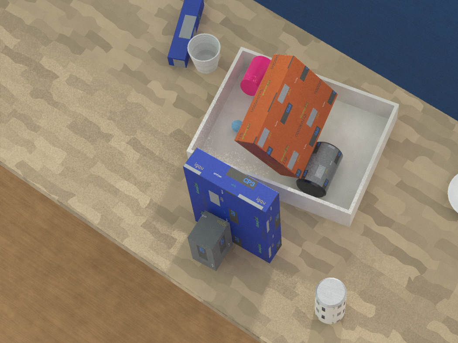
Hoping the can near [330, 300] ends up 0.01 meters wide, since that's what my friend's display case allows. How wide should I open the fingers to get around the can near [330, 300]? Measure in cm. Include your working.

Distance ≈ 228.9 cm
Edges: (315, 300), (345, 301)
Size in the image = sqrt((345 - 315)^2 + (301 - 300)^2) = 30 px
Focal length ≈ 1100 px
Physical size = distance * size in the image / focal length = 228.9 * 30 / 1100 = 6.2 cm
